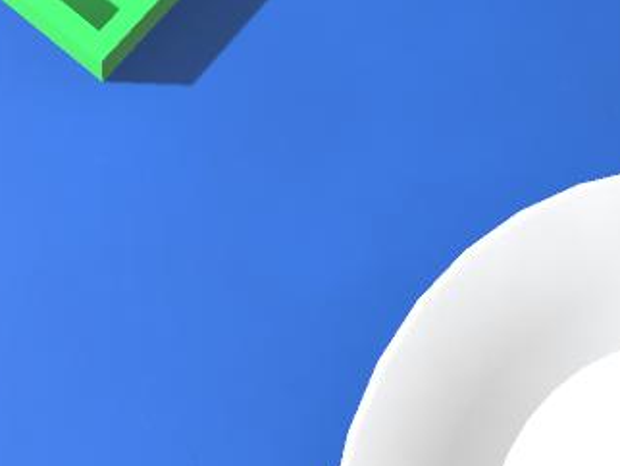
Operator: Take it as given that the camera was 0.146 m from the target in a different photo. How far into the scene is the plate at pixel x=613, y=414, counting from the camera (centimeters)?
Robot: 27.3 cm
